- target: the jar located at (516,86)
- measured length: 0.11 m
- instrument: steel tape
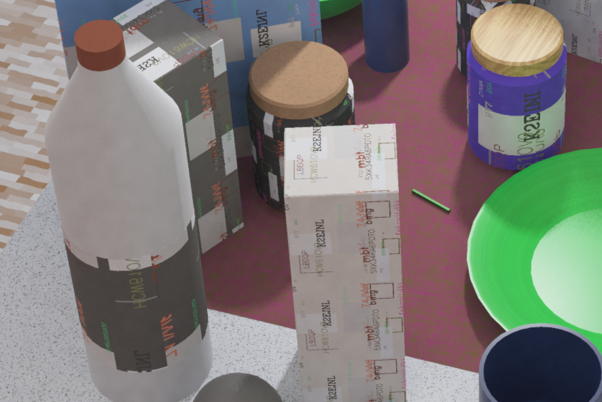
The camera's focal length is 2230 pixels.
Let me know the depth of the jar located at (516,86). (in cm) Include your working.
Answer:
Actual span = 11.0 cm, as given
Edges: (516, 4), (516, 169)
Apparent span = 169 - 4 = 165 px
Distance = focal length * actual span / apparent span = 2230 * 11.0 / 165 = 148.7 cm
